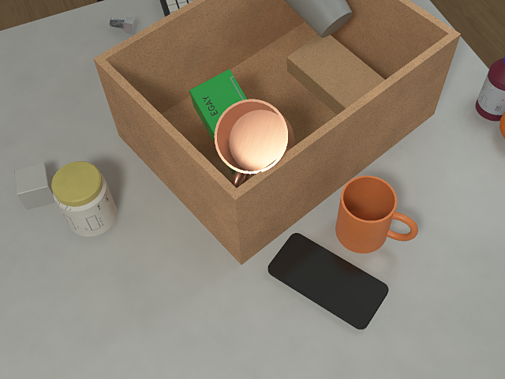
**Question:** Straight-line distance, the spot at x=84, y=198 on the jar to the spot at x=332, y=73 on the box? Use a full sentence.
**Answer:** A string stretched from the spot at x=84, y=198 on the jar to the spot at x=332, y=73 on the box would measure 40 centimetres.

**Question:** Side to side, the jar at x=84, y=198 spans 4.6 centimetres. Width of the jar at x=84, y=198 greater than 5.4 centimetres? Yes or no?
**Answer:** no

